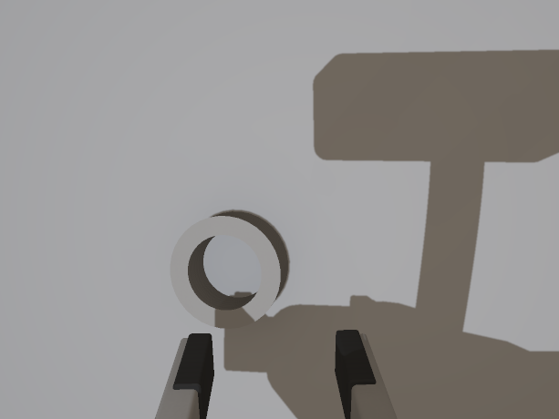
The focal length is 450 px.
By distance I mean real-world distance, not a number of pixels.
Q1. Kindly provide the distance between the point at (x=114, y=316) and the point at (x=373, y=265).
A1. Roughly 12.7 cm in a straight line.

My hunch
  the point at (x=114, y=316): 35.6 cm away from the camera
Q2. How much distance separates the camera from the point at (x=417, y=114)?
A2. About 18.7 cm.

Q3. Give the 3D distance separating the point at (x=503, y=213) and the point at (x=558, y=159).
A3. 2.9 cm

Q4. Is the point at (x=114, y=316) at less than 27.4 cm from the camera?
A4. Yes

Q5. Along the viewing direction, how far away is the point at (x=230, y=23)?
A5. Its depth is about 19.7 cm.

